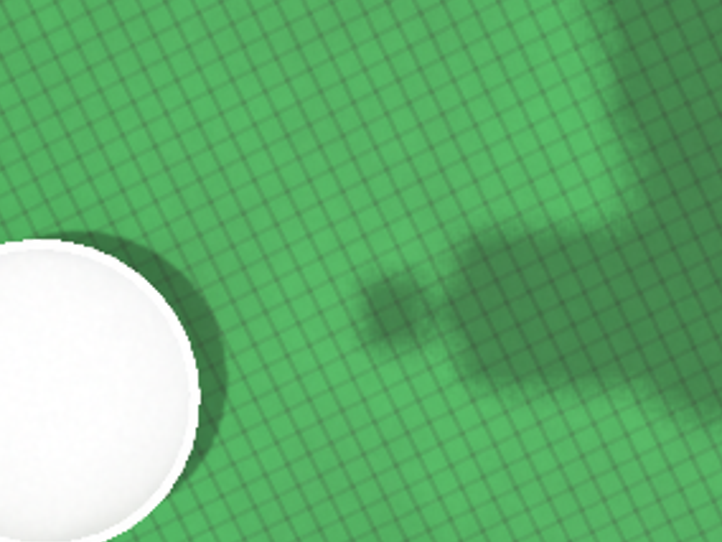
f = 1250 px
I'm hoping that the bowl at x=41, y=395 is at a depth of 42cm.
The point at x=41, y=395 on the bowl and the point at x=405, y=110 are 16cm apart.
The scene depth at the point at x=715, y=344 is 43cm.
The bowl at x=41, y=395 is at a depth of 44cm.
